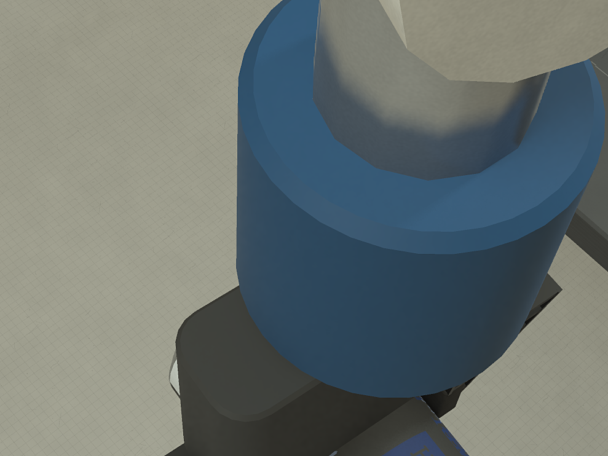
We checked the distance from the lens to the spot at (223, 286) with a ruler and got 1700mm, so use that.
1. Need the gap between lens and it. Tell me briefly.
Depth: 1700mm.
